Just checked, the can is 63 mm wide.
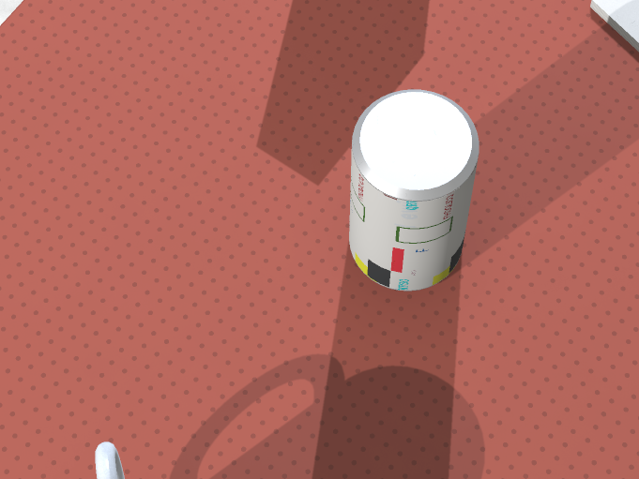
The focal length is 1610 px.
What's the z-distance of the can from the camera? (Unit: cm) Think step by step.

True size ≈ 6.3 cm, as given
Edges: (350, 187), (471, 192)
Size in the image = √((471 − 350)² + (192 − 187)²) = 121 px
Distance from the camera = focal length × true size / size in the image = 1610 × 6.3 / 121 = 83.8 cm
